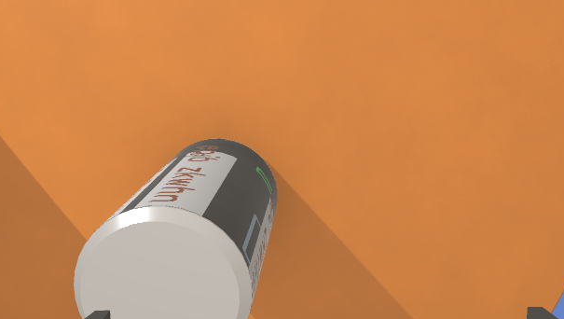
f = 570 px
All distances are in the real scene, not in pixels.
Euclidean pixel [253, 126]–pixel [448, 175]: 11 cm
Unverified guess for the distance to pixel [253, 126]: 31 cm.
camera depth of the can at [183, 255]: 21 cm
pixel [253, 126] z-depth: 32 cm
